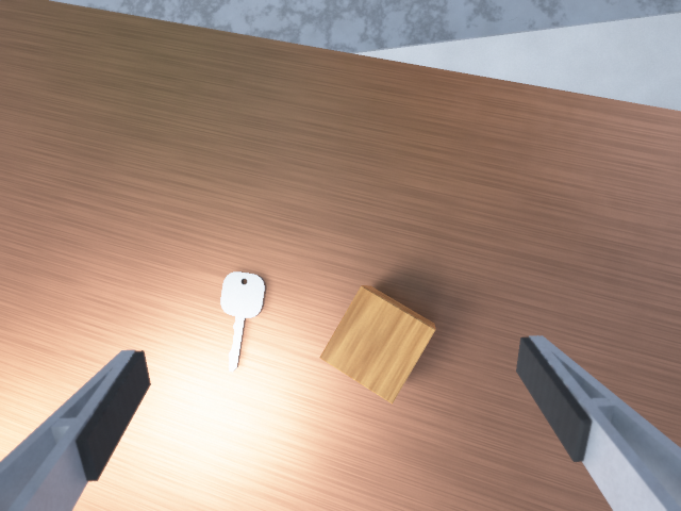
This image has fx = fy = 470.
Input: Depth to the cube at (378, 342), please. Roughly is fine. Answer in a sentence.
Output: Its depth is about 23 cm.
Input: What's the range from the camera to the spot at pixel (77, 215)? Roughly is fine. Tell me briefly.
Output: About 31 cm.
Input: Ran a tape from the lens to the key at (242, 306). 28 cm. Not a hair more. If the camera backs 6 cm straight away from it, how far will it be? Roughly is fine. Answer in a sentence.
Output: Going by the figure you gave, it's 34 cm.
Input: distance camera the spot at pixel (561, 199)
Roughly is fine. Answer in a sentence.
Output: The camera is 26 cm from the spot at pixel (561, 199).
